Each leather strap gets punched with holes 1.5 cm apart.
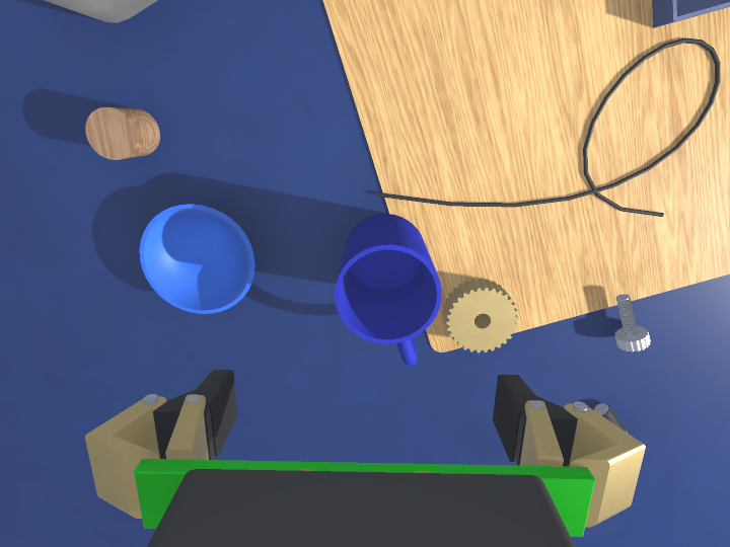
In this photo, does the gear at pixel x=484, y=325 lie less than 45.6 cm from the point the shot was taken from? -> yes
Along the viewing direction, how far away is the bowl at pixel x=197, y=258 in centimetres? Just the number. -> 36.1
